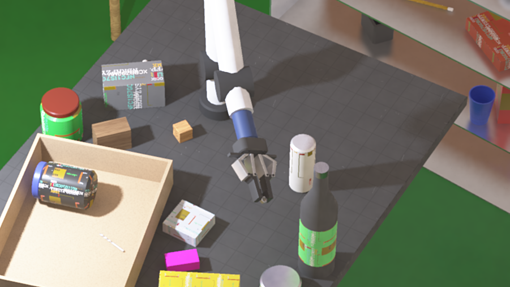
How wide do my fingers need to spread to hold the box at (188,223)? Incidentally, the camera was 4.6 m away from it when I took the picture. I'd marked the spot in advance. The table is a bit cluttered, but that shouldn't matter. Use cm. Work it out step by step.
Distance: about 460.0 cm (given)
Endpoints: (170, 214), (207, 232)
Span in the image = sqrt((207 - 170)^2 + (232 - 214)^2) = 41 px
Focal length: about 2180 px
True span = distance * span in the image / focal length = 460.0 * 41 / 2180 = 8.7 cm
